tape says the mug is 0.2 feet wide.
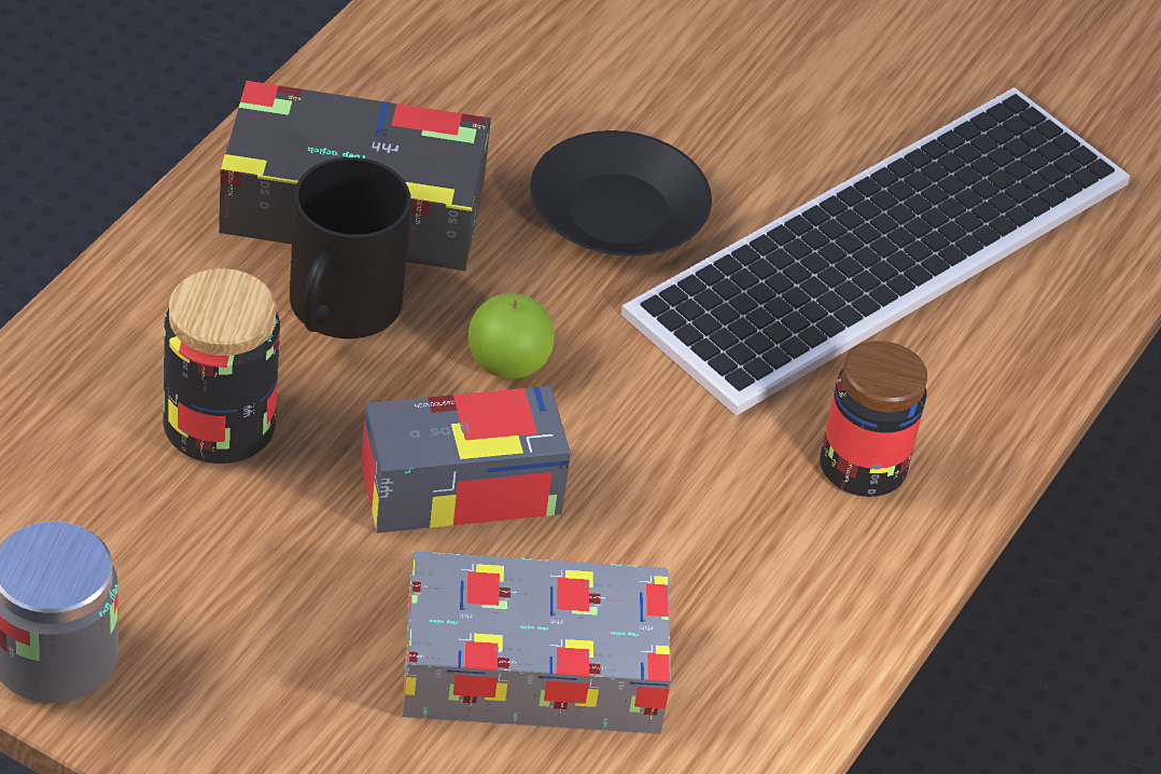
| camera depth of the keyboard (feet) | 6.1 |
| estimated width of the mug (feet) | 0.2 |
